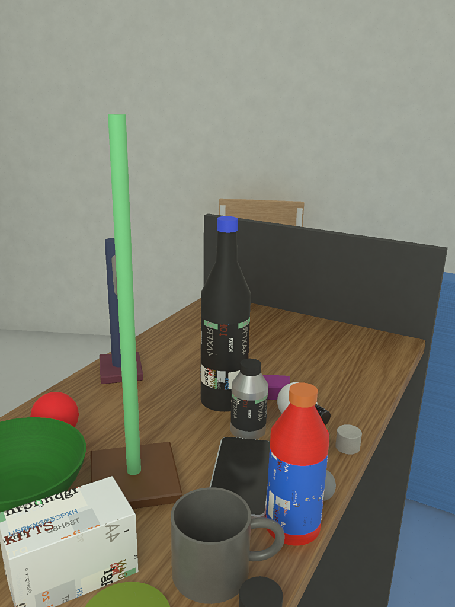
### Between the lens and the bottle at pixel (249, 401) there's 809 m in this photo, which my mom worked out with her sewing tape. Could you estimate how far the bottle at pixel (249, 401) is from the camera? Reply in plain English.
I think there's been a mix-up: it looks like 809 millimeters, not 809 m.

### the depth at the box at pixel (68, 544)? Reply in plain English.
Close to 548 millimeters.

